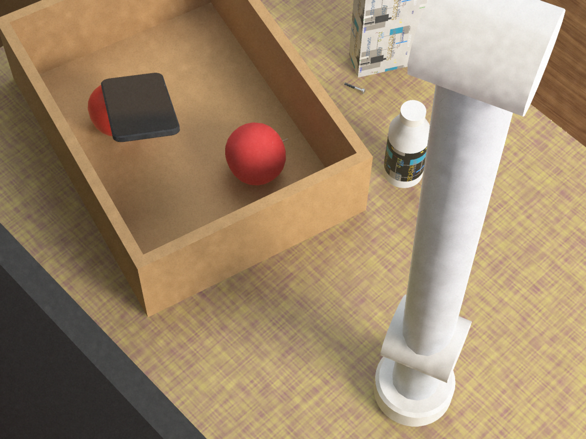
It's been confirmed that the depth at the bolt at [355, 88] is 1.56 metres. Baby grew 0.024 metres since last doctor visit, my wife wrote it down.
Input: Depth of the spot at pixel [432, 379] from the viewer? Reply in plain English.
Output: The distance from the camera to the spot at pixel [432, 379] is 1.26 metres.
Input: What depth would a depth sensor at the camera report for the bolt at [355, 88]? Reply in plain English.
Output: The distance from the camera to the bolt at [355, 88] is 1.56 metres.
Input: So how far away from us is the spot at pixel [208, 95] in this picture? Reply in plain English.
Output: Measured from the camera, the spot at pixel [208, 95] is 1.55 metres away.
